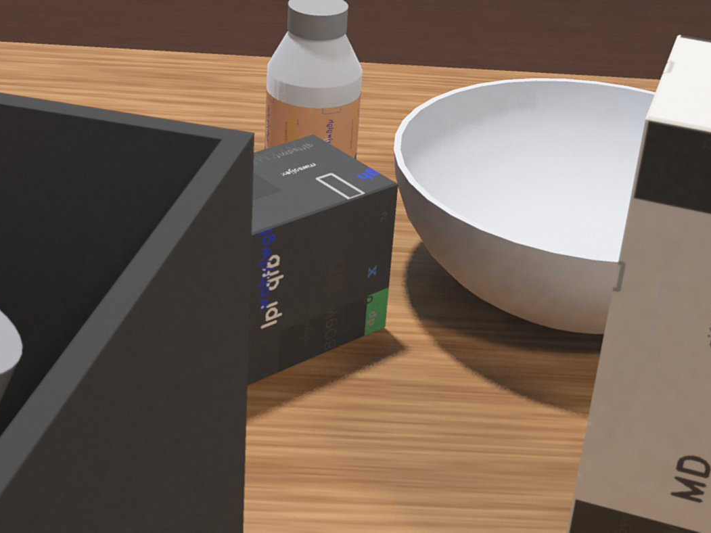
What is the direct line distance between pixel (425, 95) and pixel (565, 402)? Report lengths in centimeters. 32.5 cm
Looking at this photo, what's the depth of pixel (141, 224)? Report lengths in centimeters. 42.7 cm
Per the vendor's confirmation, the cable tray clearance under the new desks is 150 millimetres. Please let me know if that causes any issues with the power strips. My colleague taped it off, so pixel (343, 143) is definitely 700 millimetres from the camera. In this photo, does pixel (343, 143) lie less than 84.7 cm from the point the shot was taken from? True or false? true
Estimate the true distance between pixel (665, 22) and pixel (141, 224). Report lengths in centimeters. 252.8 cm
